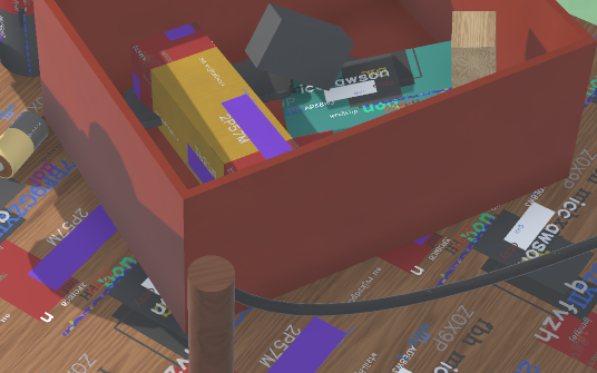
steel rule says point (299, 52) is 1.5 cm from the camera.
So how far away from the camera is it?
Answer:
About 1.54 metres, going by the photo. Is 1.5 cm a typo?
